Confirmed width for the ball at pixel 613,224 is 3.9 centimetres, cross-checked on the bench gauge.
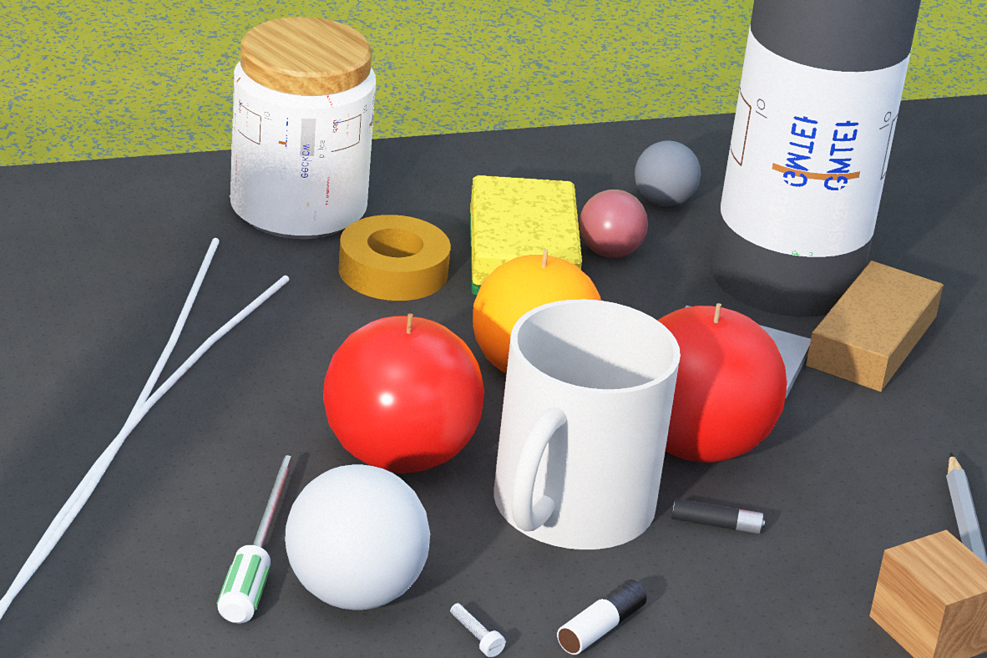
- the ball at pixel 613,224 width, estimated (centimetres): 3.9
